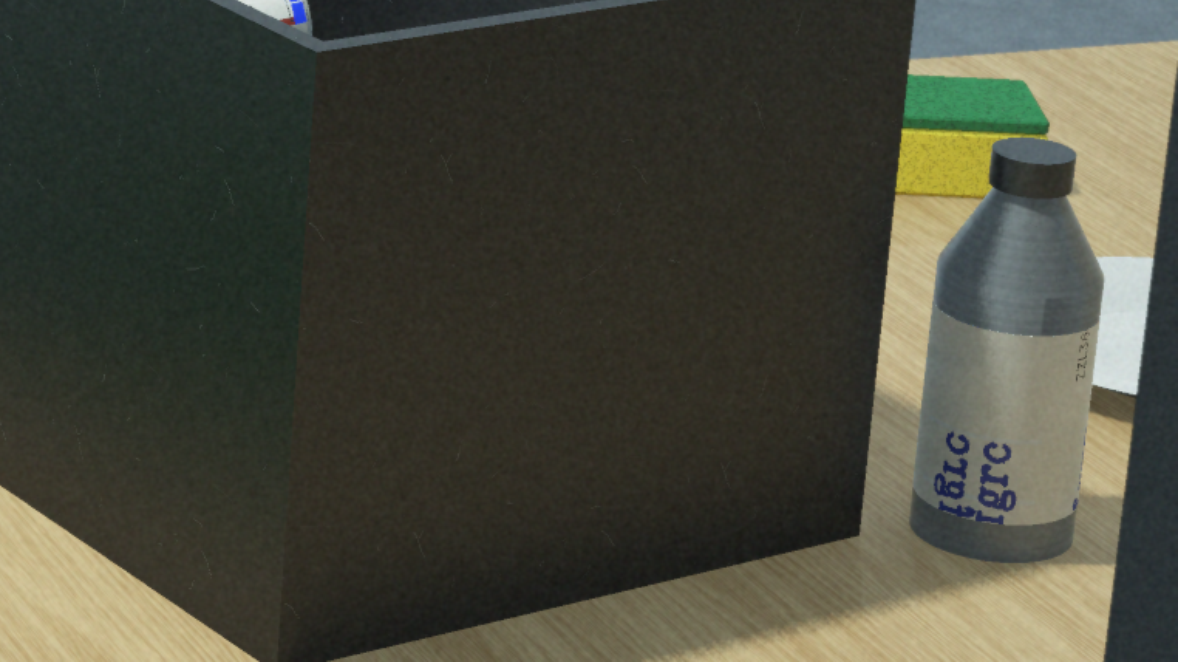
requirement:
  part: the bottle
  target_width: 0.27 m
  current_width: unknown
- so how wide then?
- 0.06 m
